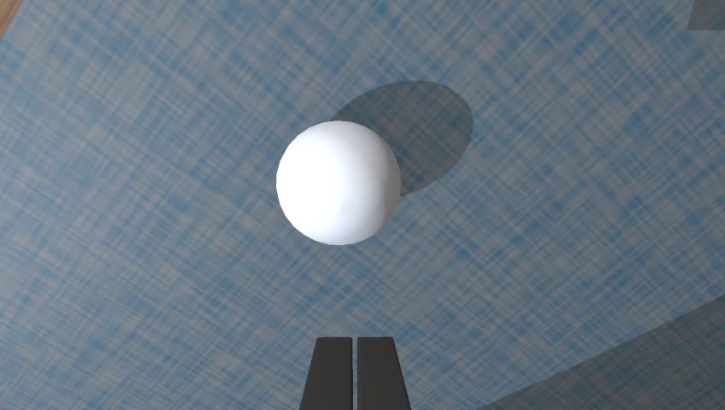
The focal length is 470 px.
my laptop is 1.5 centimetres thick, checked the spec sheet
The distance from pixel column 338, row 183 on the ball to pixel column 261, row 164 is 8.2 centimetres.
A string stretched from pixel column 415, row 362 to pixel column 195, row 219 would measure 18.4 centimetres.
